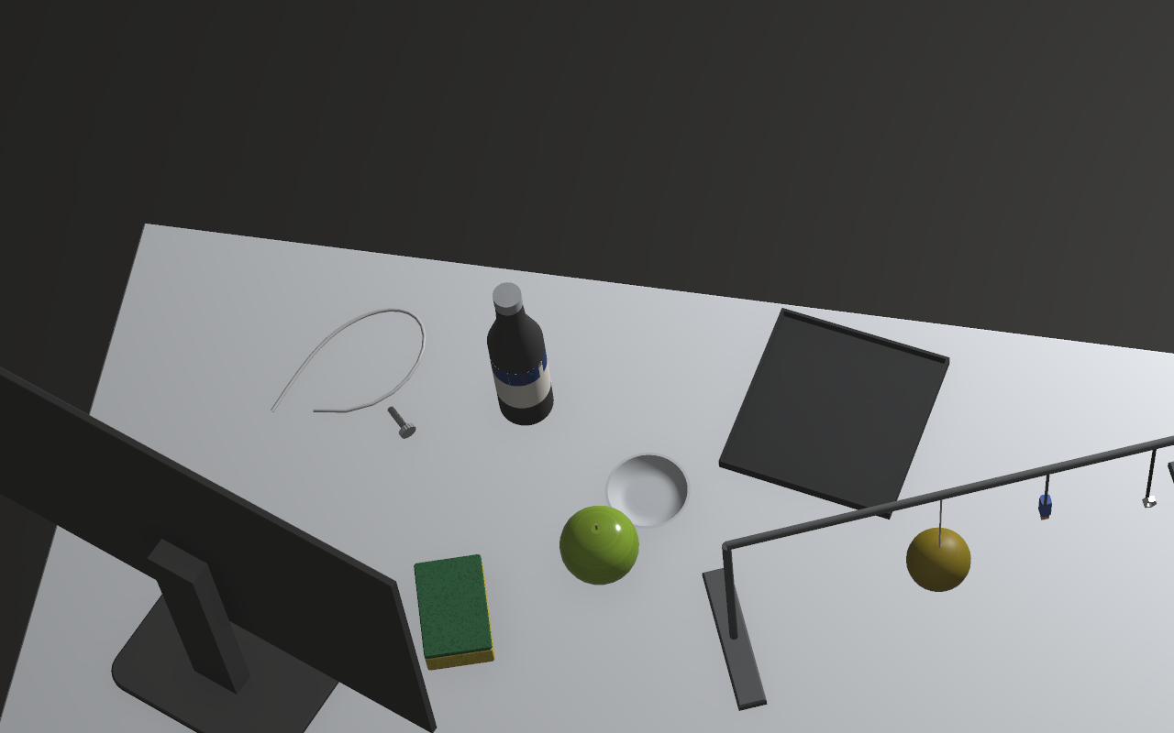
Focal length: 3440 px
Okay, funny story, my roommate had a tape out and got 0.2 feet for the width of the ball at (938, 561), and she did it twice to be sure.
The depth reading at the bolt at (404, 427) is 11.4 feet.
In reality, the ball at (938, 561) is 0.2 feet wide.
